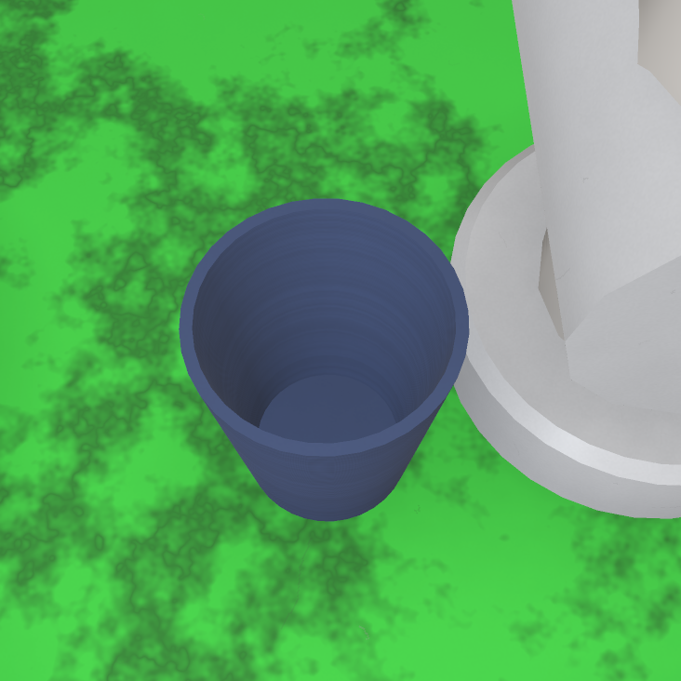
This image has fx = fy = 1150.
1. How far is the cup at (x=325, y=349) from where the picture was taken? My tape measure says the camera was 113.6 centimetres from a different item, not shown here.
32.3 centimetres
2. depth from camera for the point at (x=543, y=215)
32.2 centimetres
